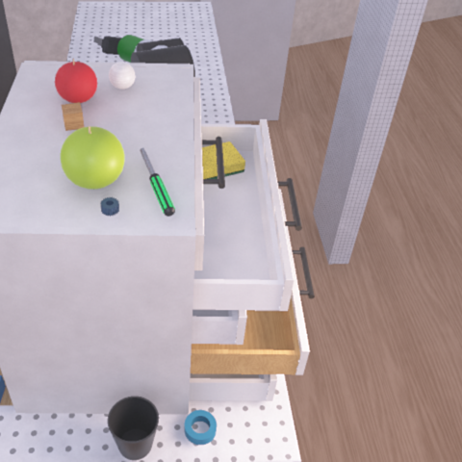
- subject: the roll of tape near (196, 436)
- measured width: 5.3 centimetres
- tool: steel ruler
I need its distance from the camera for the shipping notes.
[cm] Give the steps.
Real size ≈ 5.3 cm (given)
Opposite edges: (184, 427), (216, 427)
Size in the image = 216 − 184 = 32 px
Focal length ≈ 590 px
Depth = focal length × real size ÷ size in the image = 590 × 5.3 ÷ 32 = 97.7 cm
